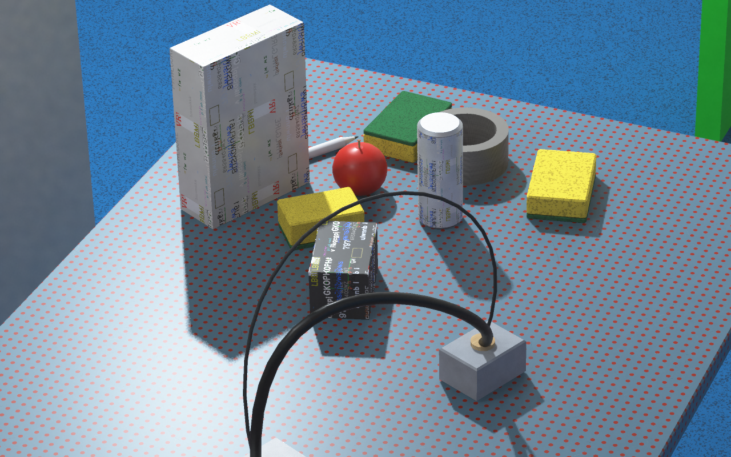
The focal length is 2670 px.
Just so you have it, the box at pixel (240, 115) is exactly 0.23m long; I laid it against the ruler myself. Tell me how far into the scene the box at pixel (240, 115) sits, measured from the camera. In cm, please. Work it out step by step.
Real size = 23.0 cm (from the question)
Edge pixels: (235, 19), (248, 211)
Size in pixels = sqrt((248 - 235)^2 + (211 - 19)^2) = 192 px
Distance = focal length * real size / size in pixels = 2670 * 23.0 / 192 = 319.8 cm
